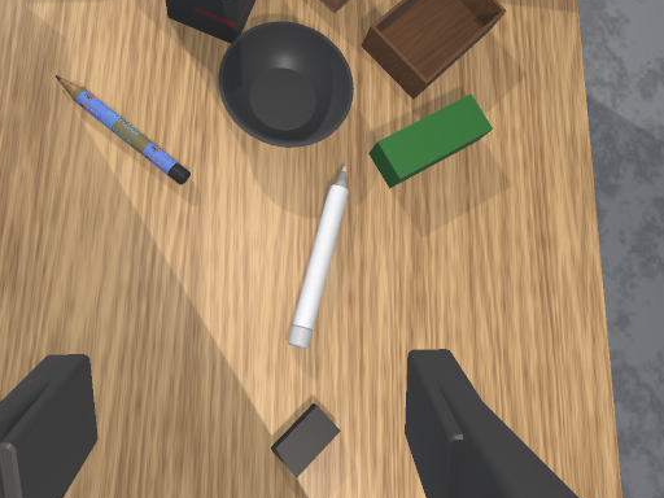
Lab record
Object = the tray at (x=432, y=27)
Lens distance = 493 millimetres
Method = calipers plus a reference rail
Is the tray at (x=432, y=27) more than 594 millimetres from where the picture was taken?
no
